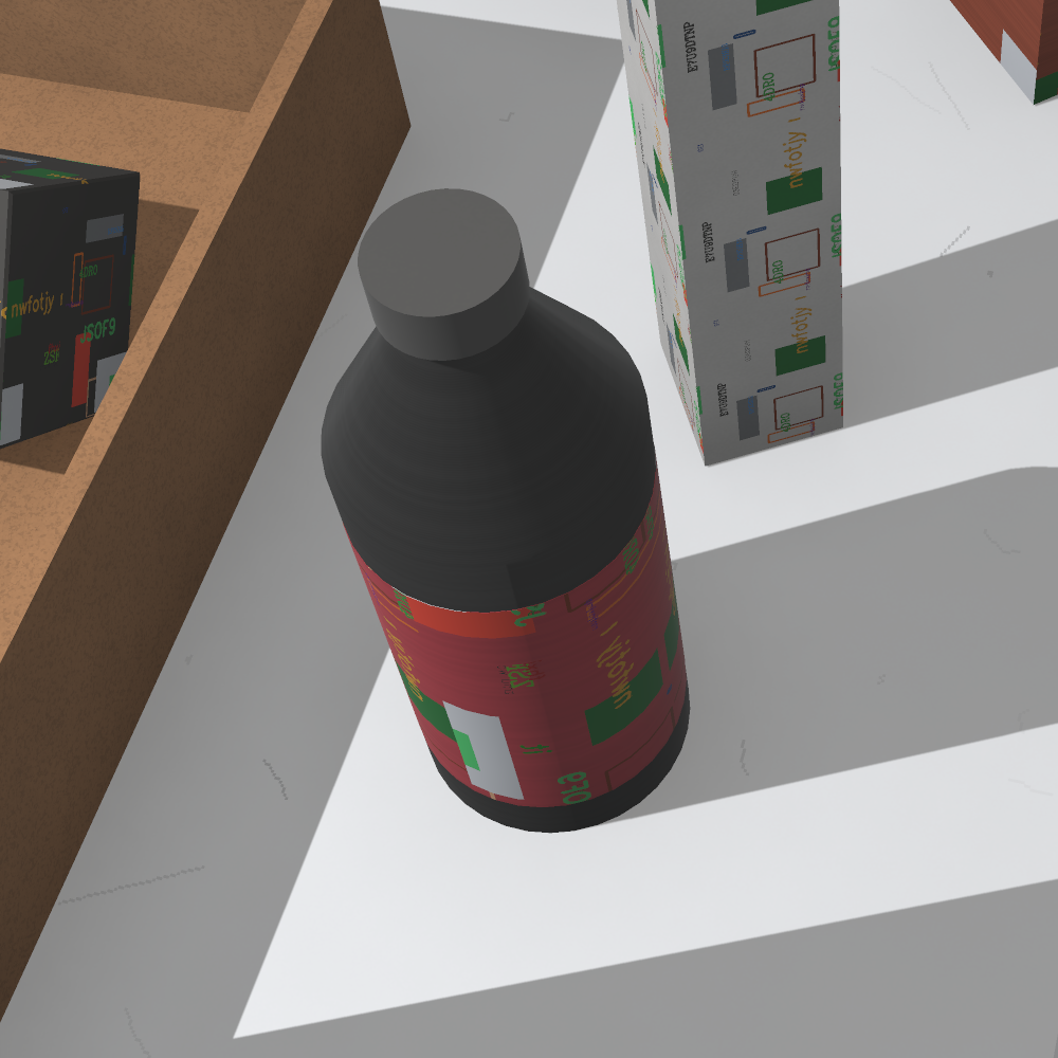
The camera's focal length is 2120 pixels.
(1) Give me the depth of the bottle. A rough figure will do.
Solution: 41 cm from the camera.
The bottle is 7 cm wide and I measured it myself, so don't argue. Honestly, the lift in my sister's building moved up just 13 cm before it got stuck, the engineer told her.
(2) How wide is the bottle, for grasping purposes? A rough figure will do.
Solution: The answer is 7 cm.
